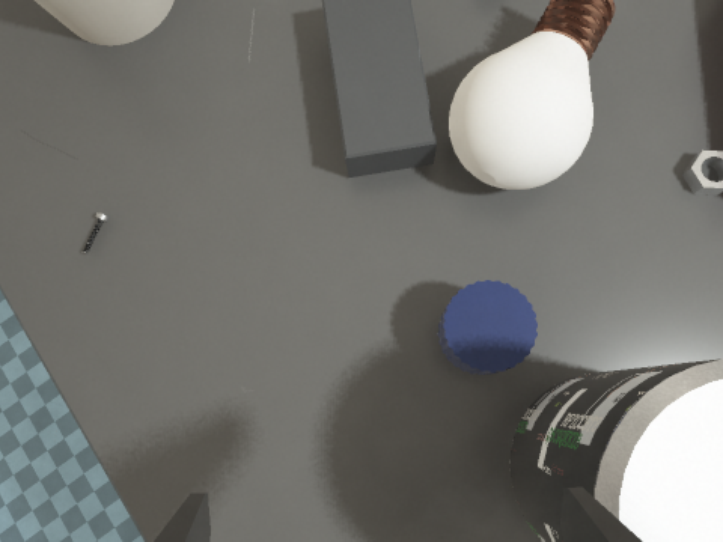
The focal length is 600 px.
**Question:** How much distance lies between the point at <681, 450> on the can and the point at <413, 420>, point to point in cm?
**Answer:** 12.3

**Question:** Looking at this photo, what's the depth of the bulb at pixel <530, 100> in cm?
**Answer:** 21.3

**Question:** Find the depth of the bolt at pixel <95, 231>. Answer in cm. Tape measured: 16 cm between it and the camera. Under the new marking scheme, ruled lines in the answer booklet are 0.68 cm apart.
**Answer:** 16

